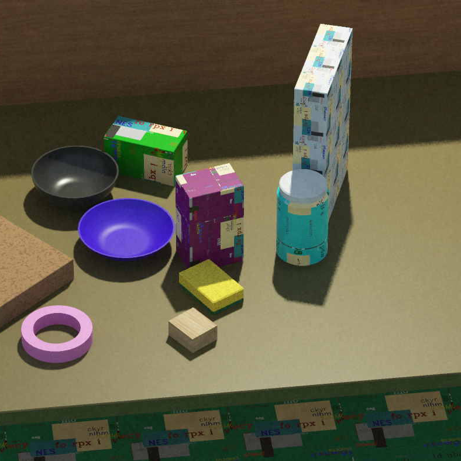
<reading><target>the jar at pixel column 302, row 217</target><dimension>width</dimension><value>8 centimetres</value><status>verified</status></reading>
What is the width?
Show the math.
Real size ≈ 8.0 cm (given)
No estimate is needed, so the answer is 8.0 cm.
